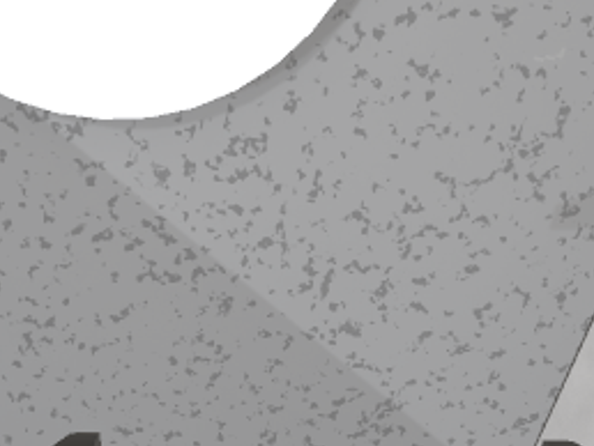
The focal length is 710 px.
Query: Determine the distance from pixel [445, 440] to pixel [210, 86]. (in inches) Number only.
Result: 3.9
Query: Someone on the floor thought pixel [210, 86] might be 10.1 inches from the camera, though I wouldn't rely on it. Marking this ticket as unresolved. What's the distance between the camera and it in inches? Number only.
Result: 5.1
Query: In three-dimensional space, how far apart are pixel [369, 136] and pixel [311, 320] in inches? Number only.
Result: 1.6
